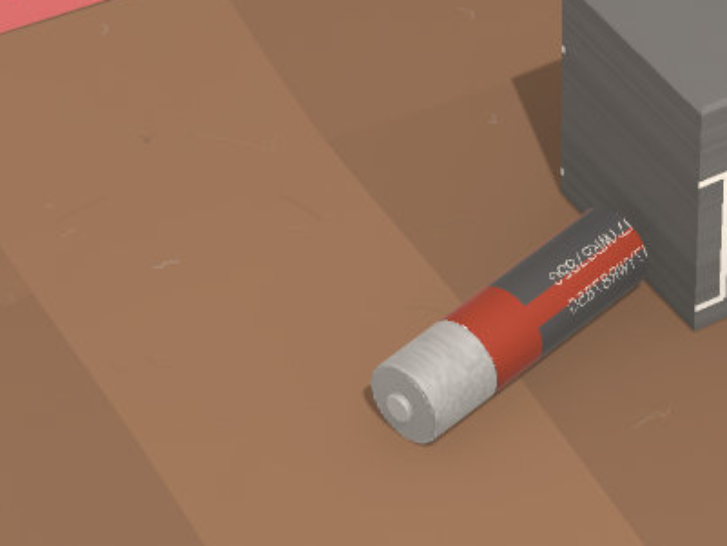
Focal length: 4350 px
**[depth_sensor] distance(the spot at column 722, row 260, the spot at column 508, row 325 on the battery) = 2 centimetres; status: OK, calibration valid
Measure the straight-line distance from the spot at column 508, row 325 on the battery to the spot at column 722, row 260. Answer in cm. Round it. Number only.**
2

